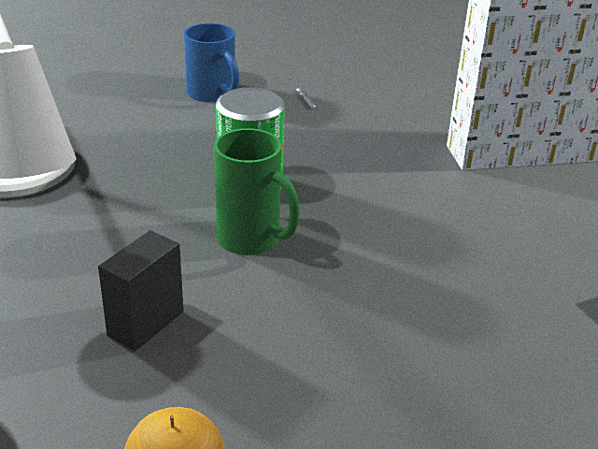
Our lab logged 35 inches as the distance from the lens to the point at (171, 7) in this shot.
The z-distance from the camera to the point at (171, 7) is 35 inches.
